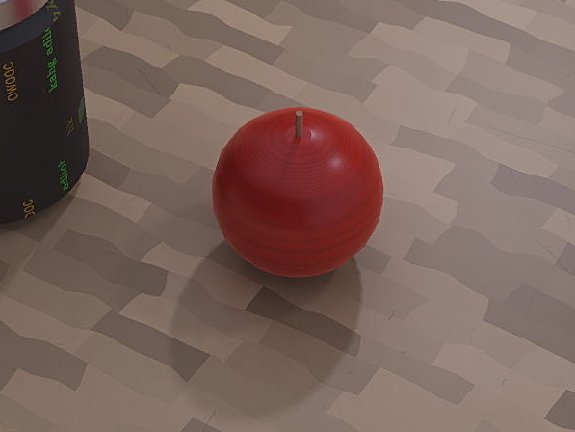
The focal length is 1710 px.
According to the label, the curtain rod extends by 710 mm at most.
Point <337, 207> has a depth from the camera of 581 mm.
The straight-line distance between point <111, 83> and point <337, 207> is 146 mm.
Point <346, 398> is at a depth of 580 mm.
